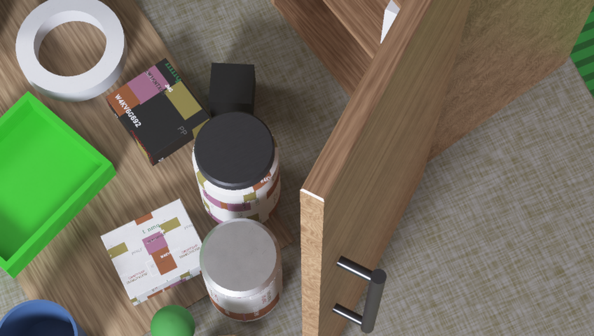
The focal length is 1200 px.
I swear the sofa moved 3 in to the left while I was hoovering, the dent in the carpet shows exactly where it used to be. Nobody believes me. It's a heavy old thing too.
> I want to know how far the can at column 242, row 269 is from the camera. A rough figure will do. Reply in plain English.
The can at column 242, row 269 is at a depth of 42 in.
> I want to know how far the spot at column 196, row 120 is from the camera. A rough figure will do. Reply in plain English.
The depth of the spot at column 196, row 120 is 48 in.
